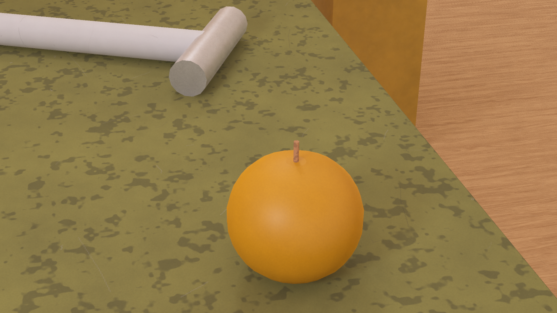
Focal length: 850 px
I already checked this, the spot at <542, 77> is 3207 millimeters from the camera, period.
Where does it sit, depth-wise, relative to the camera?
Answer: 3207 millimeters
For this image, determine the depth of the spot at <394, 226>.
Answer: 600 millimeters
